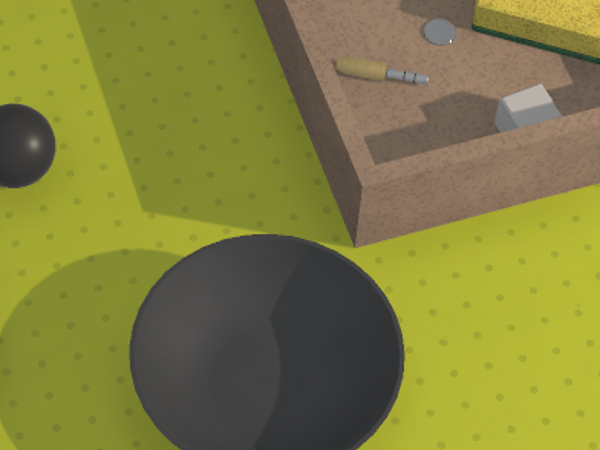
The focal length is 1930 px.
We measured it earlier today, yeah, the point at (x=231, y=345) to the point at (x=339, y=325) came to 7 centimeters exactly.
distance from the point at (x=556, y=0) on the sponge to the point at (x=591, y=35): 4 centimeters.
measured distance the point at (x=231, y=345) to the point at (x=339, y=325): 7 centimeters.
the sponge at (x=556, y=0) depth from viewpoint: 137 centimeters.
